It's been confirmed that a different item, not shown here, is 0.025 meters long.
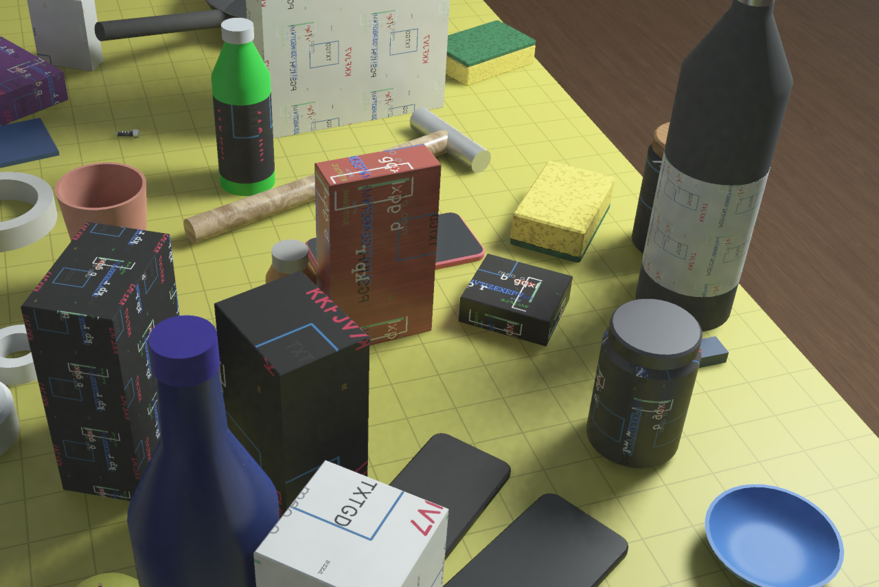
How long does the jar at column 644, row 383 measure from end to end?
It measures roughly 0.129 meters.
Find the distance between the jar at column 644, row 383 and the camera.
That's 0.798 meters.
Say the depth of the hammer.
1.106 meters, roughly.
